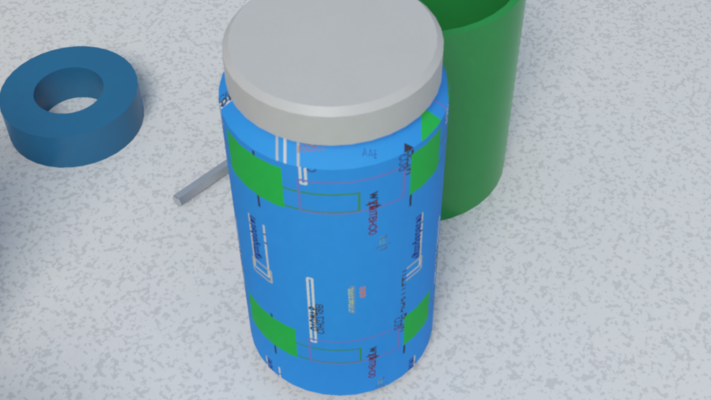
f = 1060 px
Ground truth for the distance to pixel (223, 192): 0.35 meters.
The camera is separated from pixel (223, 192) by 0.35 meters.
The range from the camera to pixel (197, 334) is 0.31 meters.
